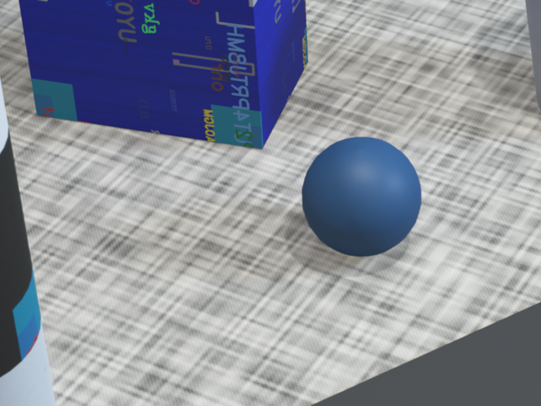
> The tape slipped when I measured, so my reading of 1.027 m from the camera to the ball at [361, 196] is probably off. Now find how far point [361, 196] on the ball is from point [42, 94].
0.162 m
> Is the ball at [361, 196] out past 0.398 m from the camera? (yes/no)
yes
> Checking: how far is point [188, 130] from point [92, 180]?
0.044 m
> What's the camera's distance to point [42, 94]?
0.731 m
